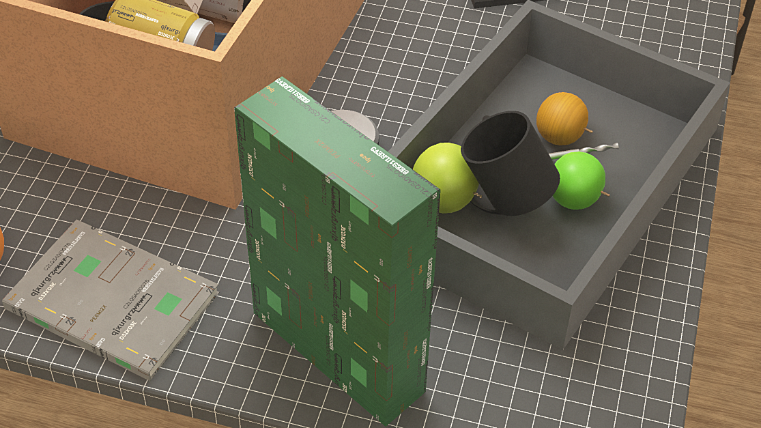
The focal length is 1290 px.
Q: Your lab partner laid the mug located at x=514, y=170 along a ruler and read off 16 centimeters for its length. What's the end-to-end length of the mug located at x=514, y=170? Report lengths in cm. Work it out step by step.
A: Physical span = 16.0 cm (given)
No estimate is needed, so the answer is 16.0 cm.
